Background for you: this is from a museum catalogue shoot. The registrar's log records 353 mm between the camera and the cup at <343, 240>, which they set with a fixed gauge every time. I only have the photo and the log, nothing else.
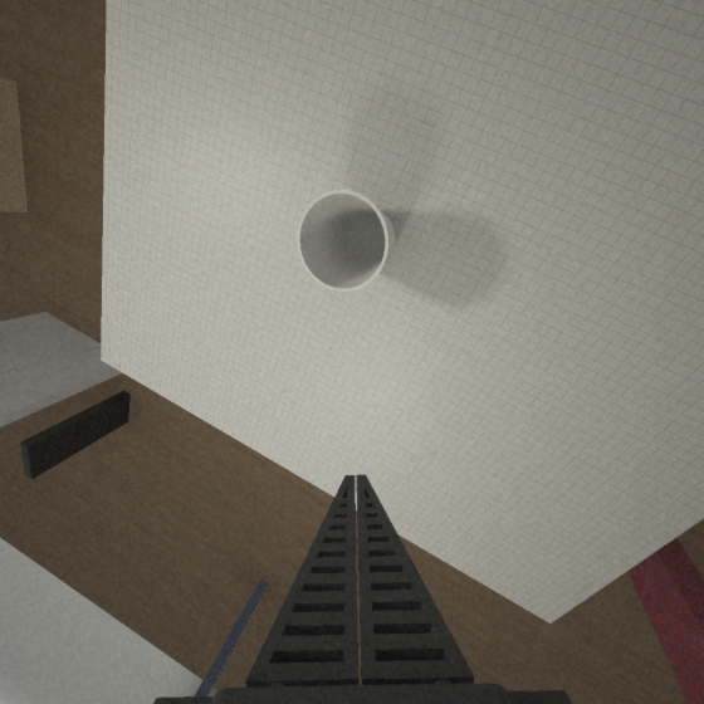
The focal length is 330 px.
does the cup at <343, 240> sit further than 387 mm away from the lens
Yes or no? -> No.
